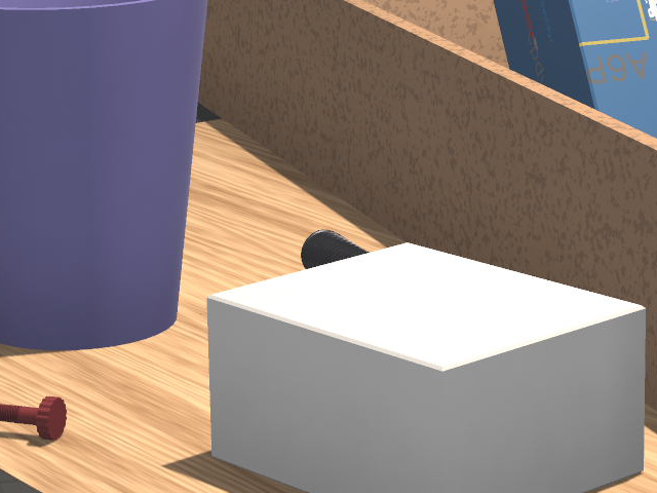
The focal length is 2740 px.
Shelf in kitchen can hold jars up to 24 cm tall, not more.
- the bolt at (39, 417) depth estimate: 75 cm
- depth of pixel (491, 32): 122 cm
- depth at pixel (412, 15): 121 cm
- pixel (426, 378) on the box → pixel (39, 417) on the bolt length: 13 cm
